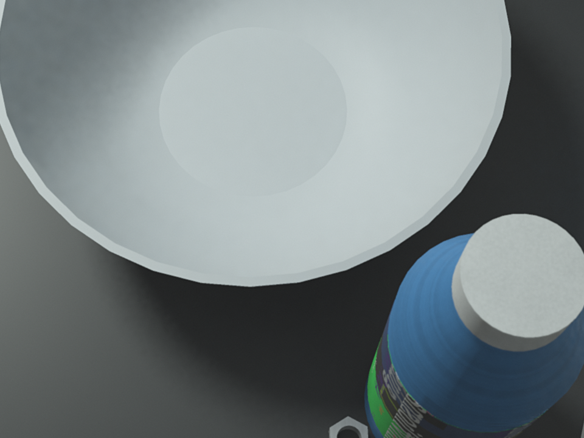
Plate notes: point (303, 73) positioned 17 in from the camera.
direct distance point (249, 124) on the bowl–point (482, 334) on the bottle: 7.2 in.
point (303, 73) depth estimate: 17 in.
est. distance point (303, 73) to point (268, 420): 5.2 in.
